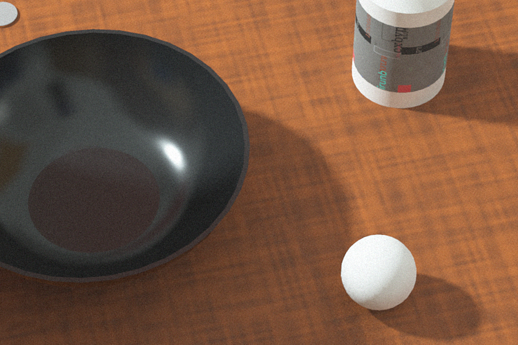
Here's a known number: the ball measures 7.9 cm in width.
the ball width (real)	7.9 cm
